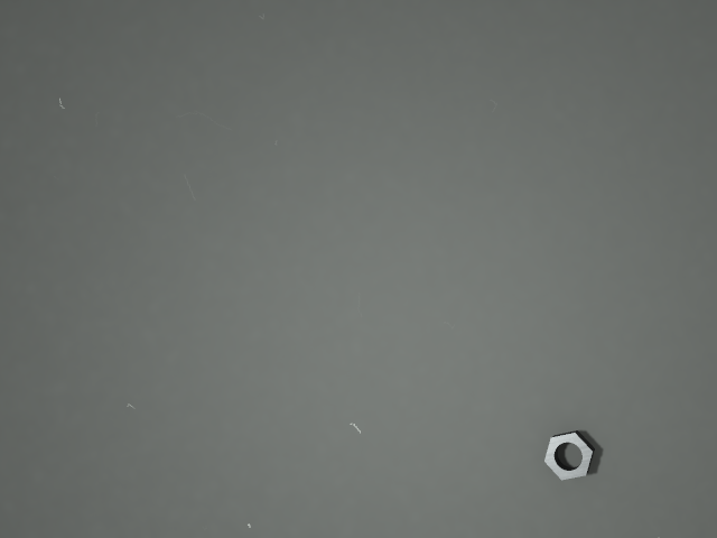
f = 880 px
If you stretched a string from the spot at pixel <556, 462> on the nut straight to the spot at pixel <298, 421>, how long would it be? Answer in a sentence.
It comes to 11cm.
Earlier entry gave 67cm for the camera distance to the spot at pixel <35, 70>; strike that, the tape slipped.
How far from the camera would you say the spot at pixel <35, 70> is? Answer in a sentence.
That's 44cm.
